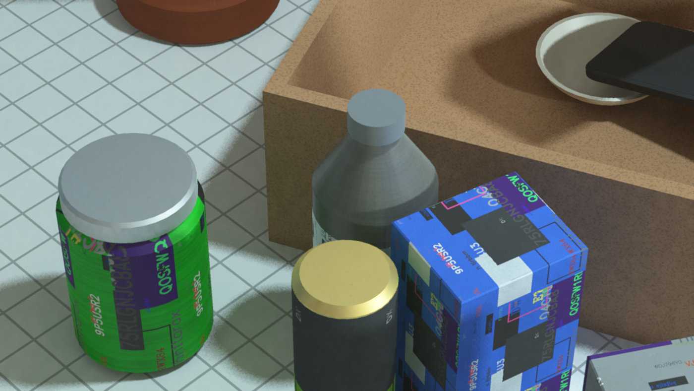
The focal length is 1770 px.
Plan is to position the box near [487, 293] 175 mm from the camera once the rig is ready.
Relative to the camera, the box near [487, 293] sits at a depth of 869 mm.
